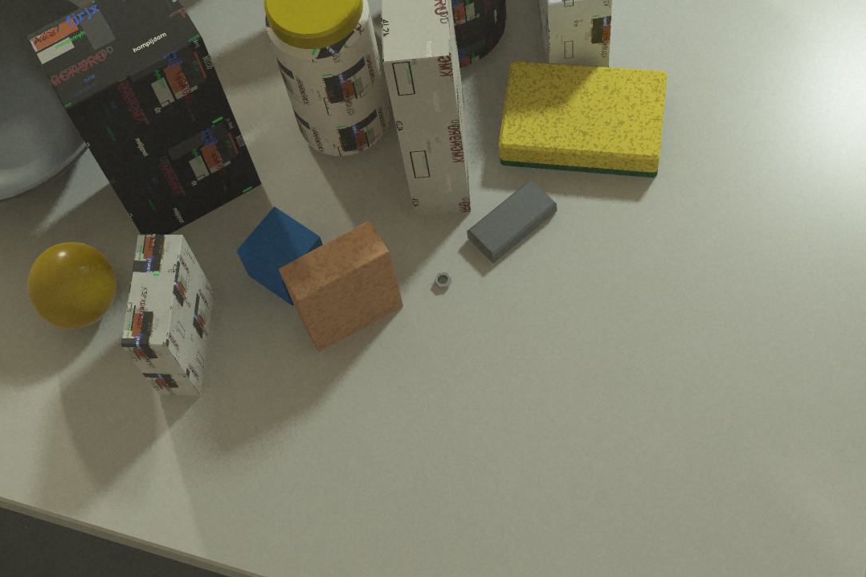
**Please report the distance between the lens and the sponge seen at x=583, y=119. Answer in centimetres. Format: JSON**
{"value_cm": 91.9}

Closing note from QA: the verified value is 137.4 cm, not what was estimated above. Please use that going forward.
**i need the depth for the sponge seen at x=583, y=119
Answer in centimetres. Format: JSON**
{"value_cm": 137.4}

